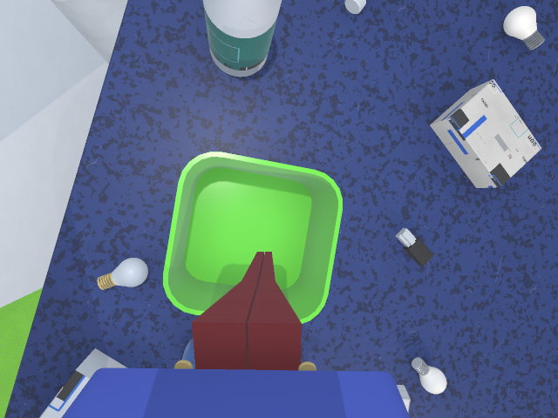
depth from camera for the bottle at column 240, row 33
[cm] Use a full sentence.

The z-distance from the camera to the bottle at column 240, row 33 is 21.6cm.

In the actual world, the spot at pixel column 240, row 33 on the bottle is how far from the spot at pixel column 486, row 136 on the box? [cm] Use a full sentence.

The Euclidean distance from the spot at pixel column 240, row 33 on the bottle to the spot at pixel column 486, row 136 on the box measures 23.7cm.

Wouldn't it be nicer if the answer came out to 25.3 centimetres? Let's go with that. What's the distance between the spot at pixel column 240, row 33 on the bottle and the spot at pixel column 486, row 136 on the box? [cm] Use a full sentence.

Taking depth into account, the spot at pixel column 240, row 33 on the bottle and the spot at pixel column 486, row 136 on the box are 23.7cm apart.

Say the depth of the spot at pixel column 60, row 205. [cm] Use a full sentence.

The distance between the lens and the spot at pixel column 60, row 205 is 98.1cm.

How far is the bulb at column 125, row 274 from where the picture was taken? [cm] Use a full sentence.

The camera is separated from the bulb at column 125, row 274 by 26cm.

